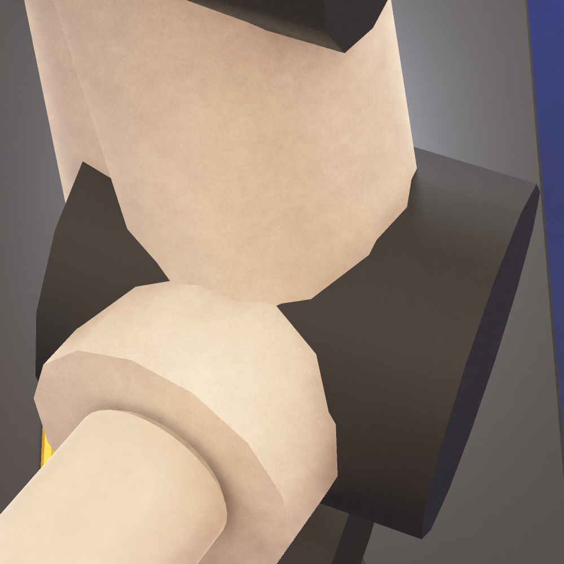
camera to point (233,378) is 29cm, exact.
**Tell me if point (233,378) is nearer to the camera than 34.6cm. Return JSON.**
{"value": true}

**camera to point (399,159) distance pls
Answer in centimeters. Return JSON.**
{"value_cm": 29.9}

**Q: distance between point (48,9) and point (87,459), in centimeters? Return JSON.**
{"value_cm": 8.3}

